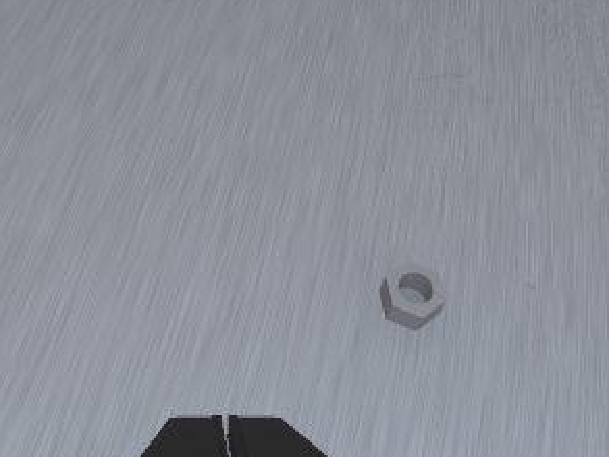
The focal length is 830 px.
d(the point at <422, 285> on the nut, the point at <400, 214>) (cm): 2.8
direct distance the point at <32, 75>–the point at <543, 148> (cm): 17.7
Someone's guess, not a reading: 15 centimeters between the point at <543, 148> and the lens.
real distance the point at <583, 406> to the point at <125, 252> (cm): 13.9
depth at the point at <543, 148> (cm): 27.9
